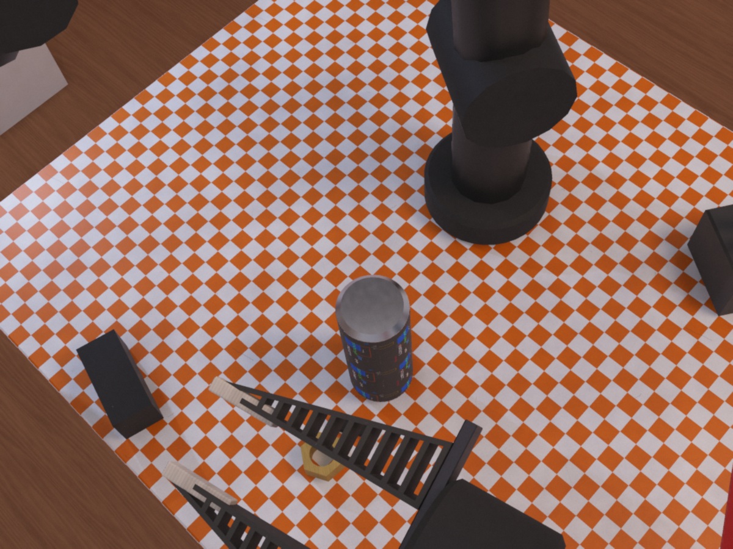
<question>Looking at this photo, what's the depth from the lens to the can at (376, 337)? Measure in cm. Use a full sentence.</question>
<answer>The can at (376, 337) has a depth from the camera of 61.1 cm.</answer>
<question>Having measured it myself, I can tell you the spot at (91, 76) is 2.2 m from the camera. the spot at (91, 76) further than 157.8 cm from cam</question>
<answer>Yes</answer>
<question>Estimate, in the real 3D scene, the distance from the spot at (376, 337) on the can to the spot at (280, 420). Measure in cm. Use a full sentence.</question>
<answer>The direct distance between the spot at (376, 337) on the can and the spot at (280, 420) works out to 21.8 cm.</answer>
